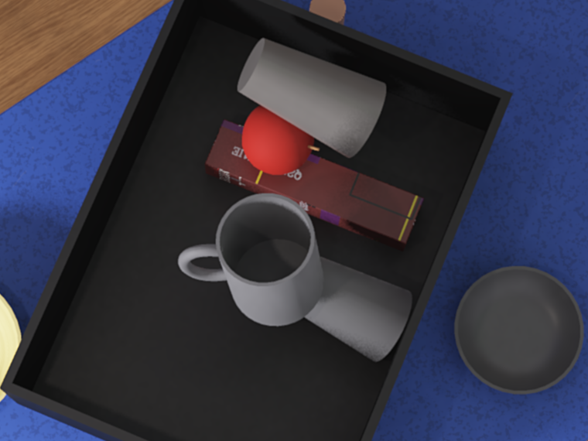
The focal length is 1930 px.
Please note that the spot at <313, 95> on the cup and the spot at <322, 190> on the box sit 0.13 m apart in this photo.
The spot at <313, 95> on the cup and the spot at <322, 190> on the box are 0.13 m apart.
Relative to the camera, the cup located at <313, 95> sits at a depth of 1.66 m.
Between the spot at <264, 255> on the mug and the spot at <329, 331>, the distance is 0.09 m.
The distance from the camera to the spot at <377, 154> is 1.81 m.
